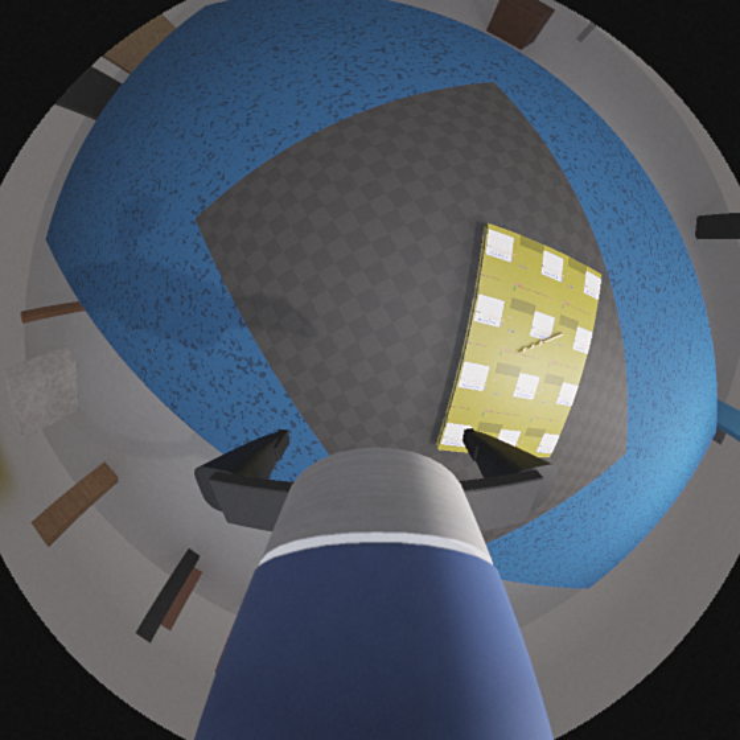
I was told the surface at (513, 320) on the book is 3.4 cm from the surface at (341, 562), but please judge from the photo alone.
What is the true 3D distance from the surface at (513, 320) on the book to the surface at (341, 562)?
23.3 cm
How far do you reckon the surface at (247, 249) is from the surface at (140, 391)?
166.6 cm
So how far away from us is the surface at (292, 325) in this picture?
22.6 cm
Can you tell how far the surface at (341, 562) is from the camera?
3.1 cm
